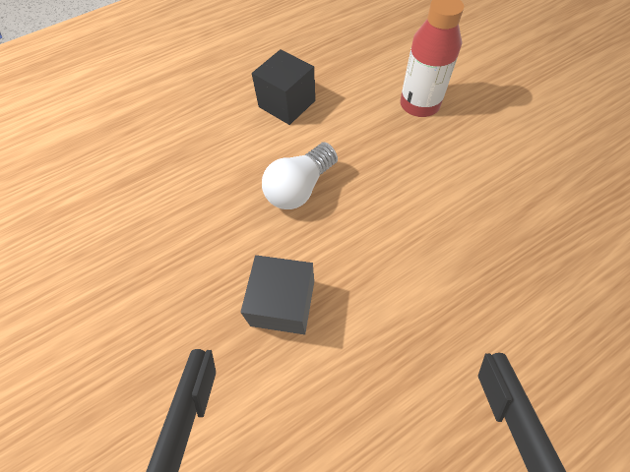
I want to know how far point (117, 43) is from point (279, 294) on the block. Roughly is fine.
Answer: approx. 45 cm
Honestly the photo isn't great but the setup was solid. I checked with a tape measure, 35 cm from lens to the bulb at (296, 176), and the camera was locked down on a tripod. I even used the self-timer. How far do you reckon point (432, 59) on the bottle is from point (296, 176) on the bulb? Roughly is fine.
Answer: approx. 18 cm
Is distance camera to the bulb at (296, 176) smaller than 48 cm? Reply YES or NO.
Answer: YES
